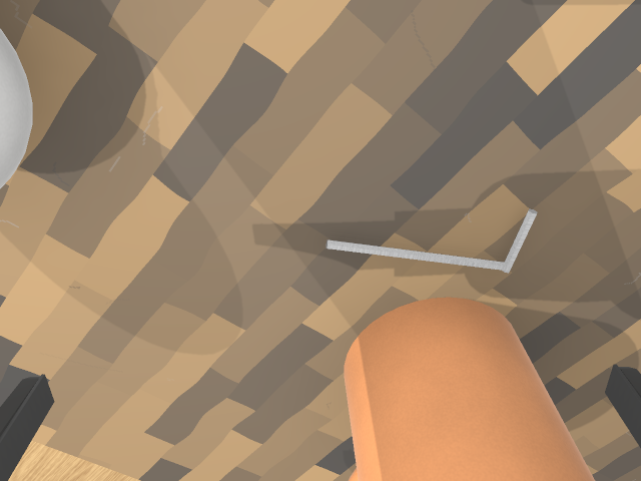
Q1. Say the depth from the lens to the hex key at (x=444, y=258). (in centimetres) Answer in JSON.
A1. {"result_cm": 17.8}

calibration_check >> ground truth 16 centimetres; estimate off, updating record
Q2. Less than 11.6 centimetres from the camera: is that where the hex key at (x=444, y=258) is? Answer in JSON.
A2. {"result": false}

